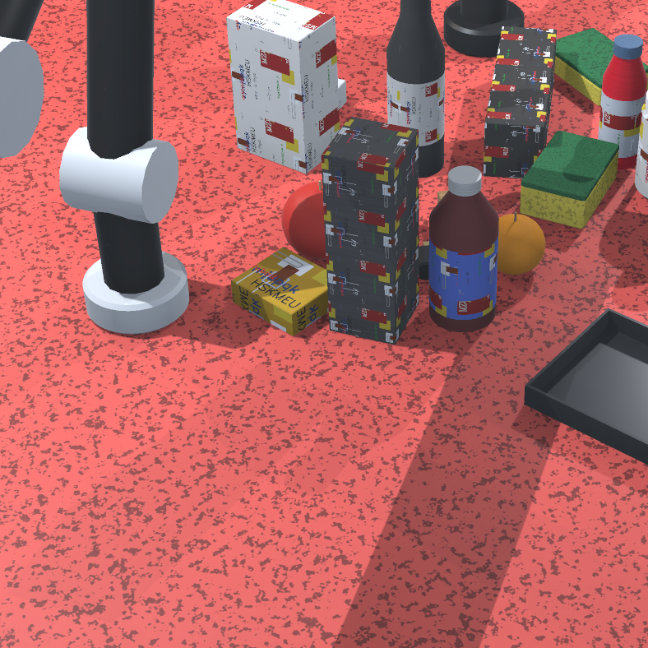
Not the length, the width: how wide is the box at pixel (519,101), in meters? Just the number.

0.07

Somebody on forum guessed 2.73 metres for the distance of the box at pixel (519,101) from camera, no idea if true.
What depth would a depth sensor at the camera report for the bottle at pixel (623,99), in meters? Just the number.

1.67

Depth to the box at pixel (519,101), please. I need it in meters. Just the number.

1.71

